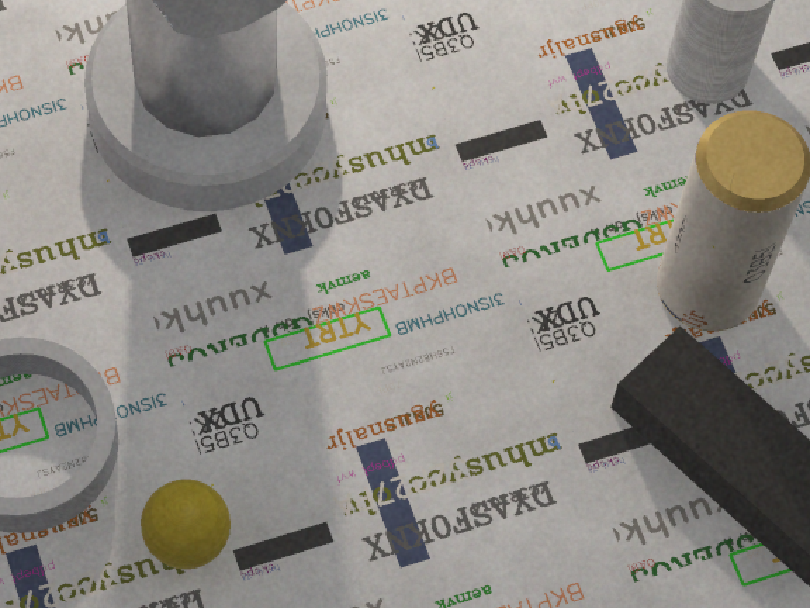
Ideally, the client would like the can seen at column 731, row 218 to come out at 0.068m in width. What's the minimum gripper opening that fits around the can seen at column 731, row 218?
About 0.052m.
